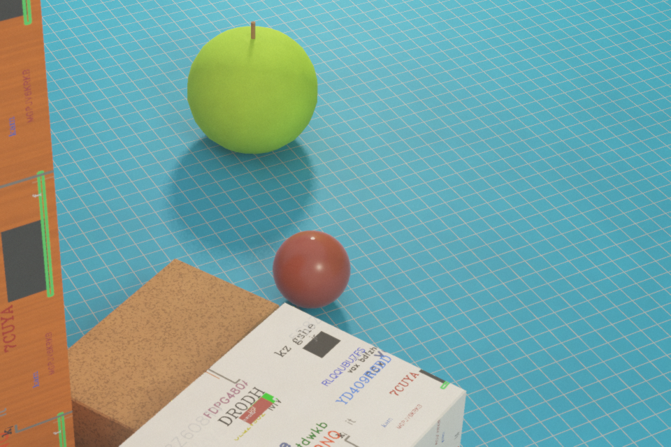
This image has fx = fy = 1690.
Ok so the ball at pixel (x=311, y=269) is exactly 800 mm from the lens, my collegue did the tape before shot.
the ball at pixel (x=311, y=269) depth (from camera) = 800 mm
